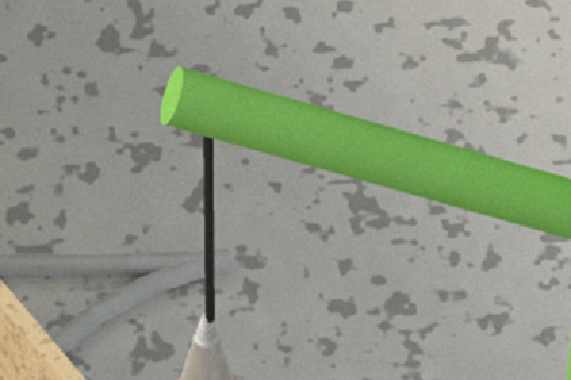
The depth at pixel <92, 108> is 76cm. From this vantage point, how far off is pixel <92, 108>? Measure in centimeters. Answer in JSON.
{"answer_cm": 76}
